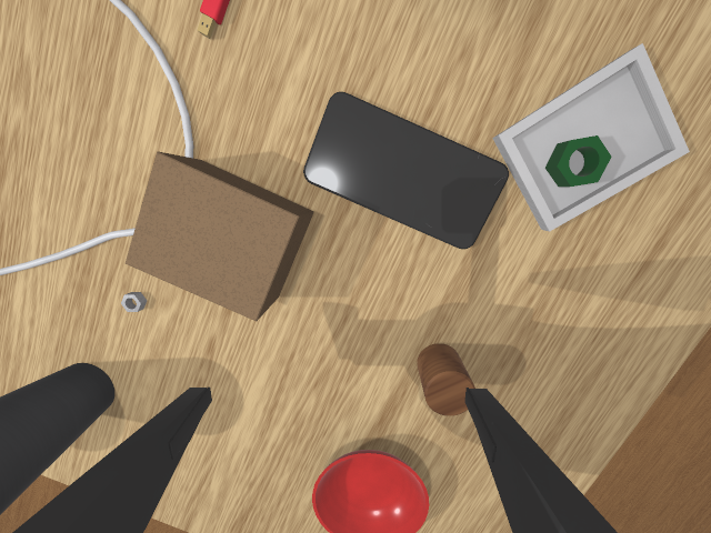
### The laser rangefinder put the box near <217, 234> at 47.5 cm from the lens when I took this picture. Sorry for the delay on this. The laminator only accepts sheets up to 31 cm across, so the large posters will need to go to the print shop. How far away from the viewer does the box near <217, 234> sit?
47.5 cm

